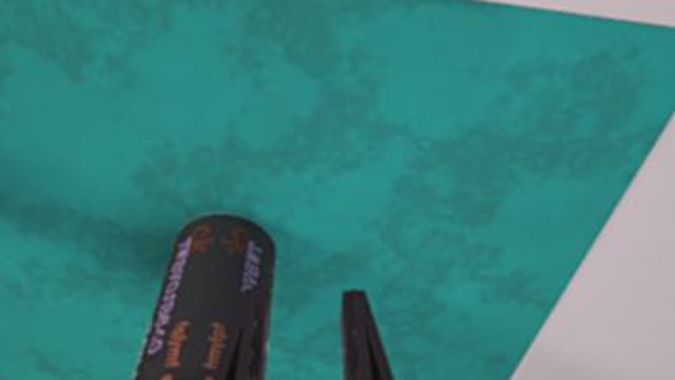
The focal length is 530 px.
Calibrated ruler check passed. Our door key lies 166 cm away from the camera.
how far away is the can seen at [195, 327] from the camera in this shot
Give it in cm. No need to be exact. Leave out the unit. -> 26
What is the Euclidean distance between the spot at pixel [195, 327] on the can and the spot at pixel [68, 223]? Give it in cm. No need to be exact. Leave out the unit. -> 14
